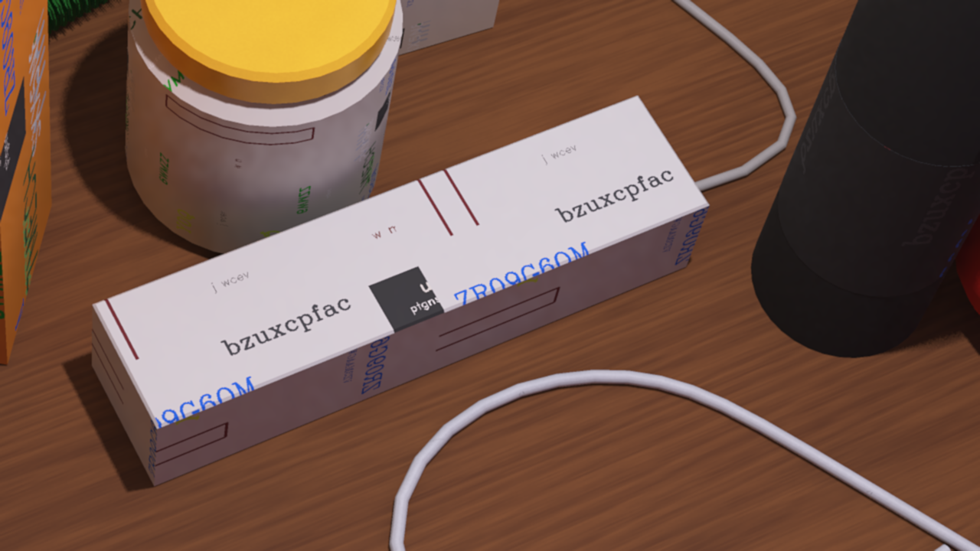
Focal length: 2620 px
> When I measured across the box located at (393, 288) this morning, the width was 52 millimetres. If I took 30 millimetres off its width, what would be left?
It works out to 22 millimetres.
